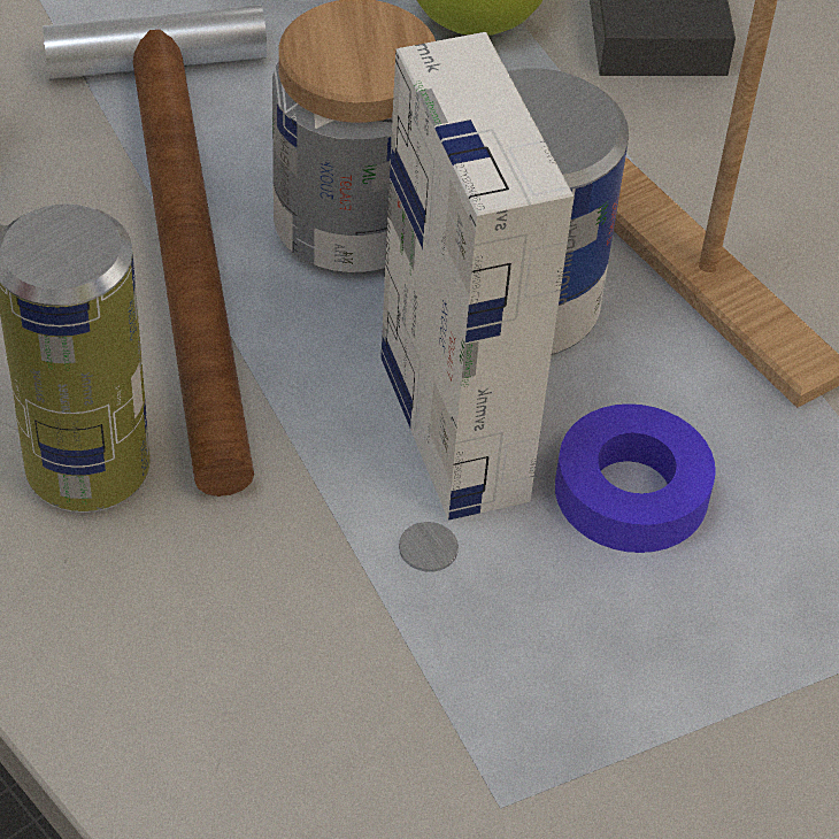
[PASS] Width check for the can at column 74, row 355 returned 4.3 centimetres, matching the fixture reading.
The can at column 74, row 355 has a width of 4.3 centimetres.
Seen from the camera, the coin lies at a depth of 70.7 centimetres.
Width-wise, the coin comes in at 2 centimetres.
